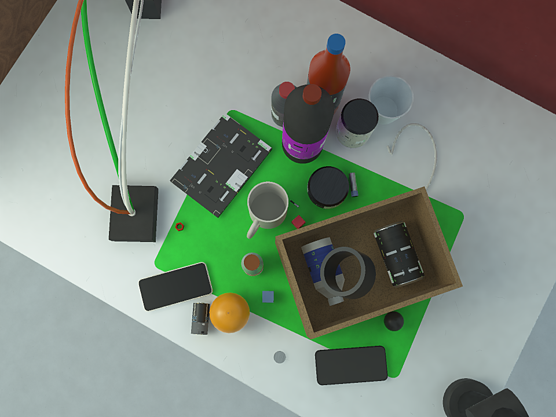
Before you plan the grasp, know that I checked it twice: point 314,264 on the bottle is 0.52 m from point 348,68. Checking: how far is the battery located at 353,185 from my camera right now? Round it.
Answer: 1.72 m
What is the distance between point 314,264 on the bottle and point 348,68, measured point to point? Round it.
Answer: 0.52 m
